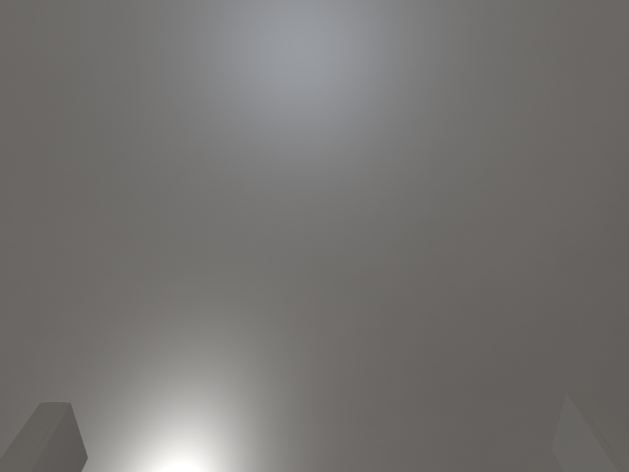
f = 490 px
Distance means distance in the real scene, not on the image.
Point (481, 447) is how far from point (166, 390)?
5.1 in
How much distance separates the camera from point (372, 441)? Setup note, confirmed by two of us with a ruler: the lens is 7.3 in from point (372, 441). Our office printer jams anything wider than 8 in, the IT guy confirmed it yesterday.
7.3 in
